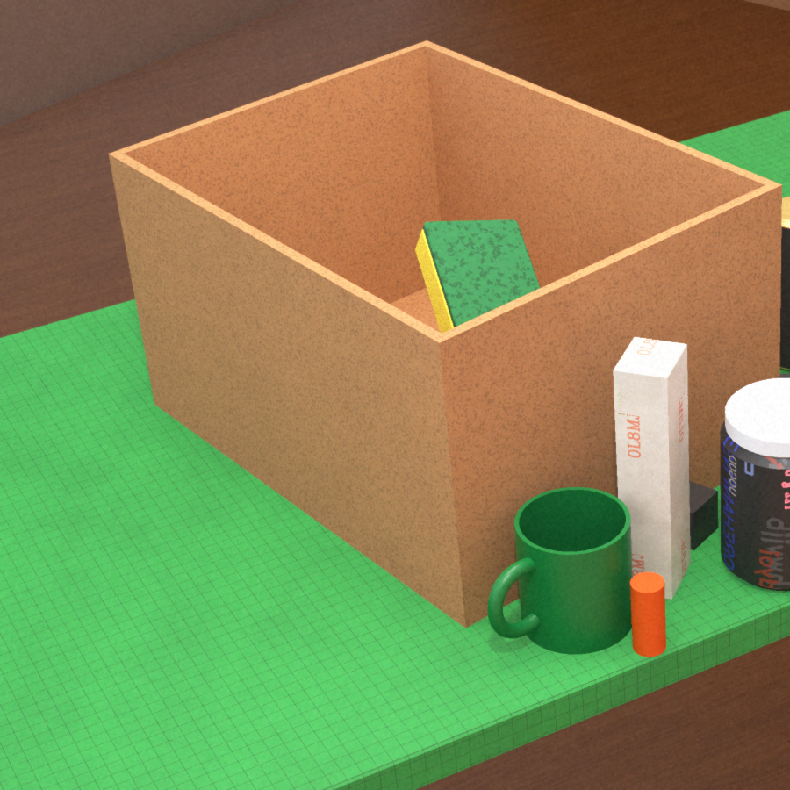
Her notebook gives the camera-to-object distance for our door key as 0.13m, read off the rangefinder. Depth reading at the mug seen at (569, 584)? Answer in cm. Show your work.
True size ~ 8.5 cm
Opposite edges: (504, 569), (632, 571)
Size in pixels = sqrt((632 - 504)**2 + (571 - 569)**2) = 128 px
Focal length ~ 1960 px
Depth = focal length * true size / size in pixels = 1960 * 8.5 / 128 = 130.2 cm
